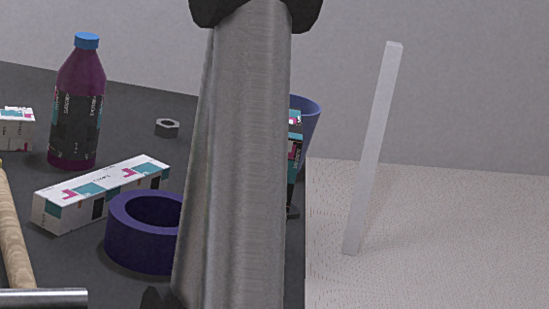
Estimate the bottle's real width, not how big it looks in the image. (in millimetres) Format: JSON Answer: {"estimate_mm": 58}
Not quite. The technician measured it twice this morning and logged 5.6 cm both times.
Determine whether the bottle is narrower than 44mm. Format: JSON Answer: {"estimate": false}
